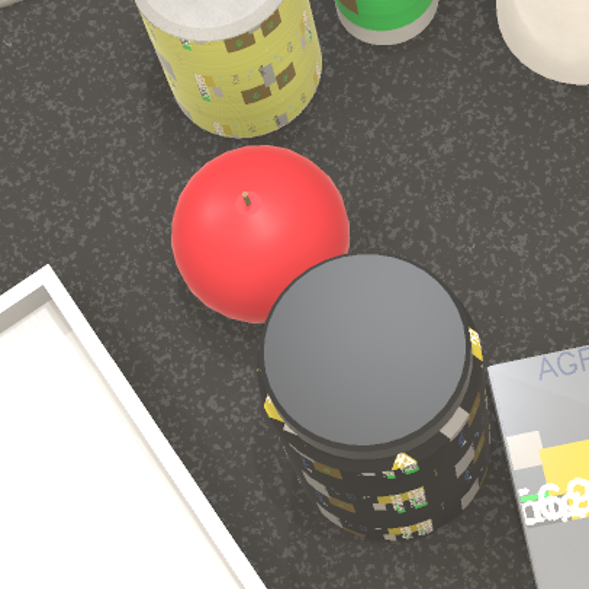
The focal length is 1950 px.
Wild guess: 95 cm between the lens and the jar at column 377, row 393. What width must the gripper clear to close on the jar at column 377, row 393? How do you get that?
Distance ≈ 75.4 cm
Edge pixels: (265, 408), (484, 383)
Size in pixels = √((484 - 265)² + (408 - 383)²) = 220 px
Actual size = distance · size in pixels / focal length = 75.4 · 220 / 1950 = 8.5 cm
